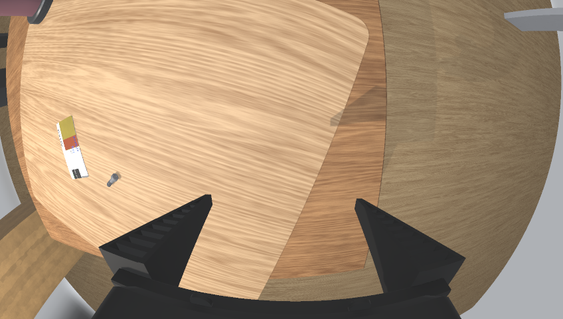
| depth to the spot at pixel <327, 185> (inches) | 7.5 |
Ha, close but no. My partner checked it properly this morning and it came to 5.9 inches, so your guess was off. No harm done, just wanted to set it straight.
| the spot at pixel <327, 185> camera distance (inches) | 5.9 |
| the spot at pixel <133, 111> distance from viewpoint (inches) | 5 |
